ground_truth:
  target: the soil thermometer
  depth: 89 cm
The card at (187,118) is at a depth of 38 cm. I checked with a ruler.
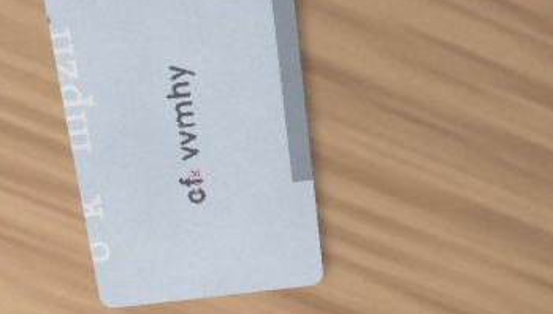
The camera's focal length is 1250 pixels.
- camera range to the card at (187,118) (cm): 38
